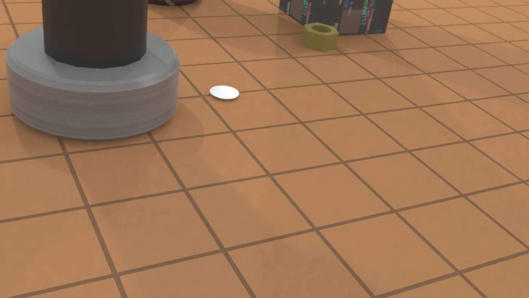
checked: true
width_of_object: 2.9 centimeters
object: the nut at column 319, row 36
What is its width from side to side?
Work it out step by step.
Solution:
Physical span = 2.9 cm (as stated)
Answer: 2.9 cm
